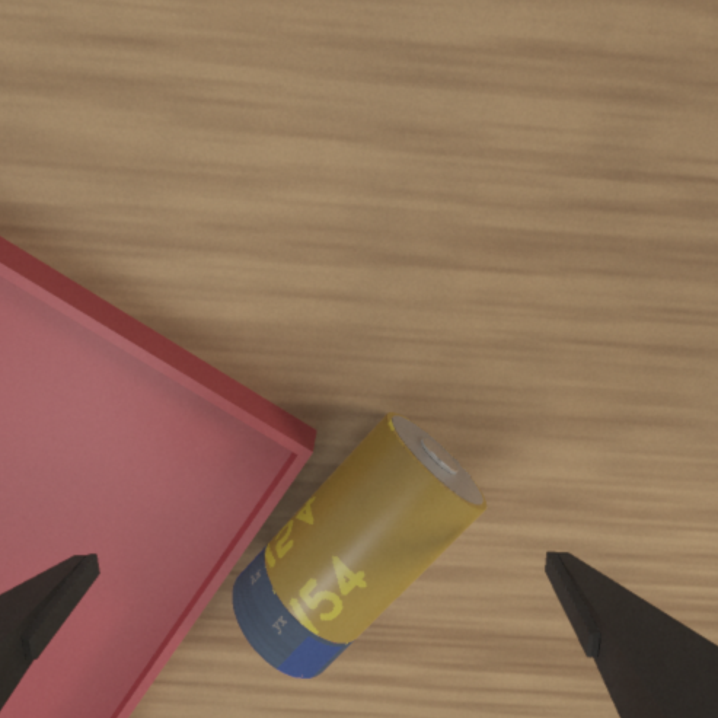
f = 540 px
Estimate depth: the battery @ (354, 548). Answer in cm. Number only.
12.2
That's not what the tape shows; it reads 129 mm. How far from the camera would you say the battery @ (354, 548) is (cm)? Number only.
12.9
